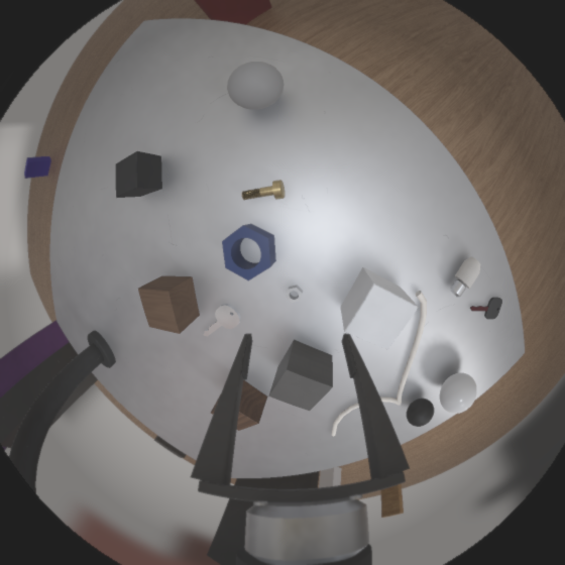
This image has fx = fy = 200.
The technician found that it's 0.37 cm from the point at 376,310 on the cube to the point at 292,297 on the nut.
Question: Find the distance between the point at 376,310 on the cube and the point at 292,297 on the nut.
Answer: It looks closer to 8 cm, so I'd double-check that 0.37 cm.

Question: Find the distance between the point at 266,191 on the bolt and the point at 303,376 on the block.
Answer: 15 cm

